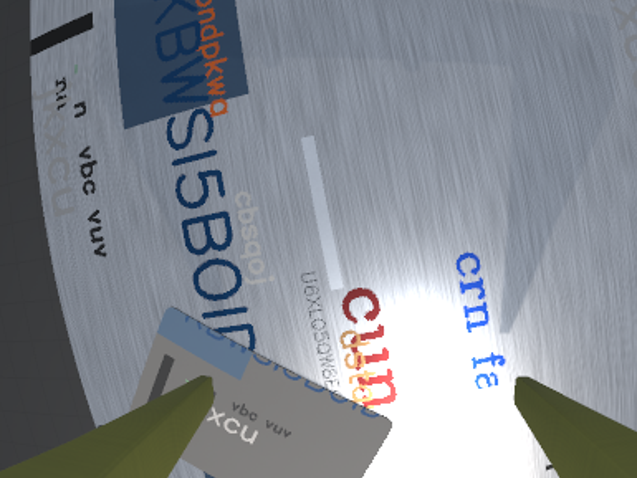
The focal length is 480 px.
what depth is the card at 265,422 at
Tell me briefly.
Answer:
0.157 m, roughly.
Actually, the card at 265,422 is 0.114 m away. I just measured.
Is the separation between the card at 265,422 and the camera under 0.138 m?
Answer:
Yep.
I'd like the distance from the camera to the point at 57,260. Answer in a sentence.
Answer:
That's 0.121 m.
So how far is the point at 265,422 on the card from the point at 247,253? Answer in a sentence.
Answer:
It comes to 0.042 m.
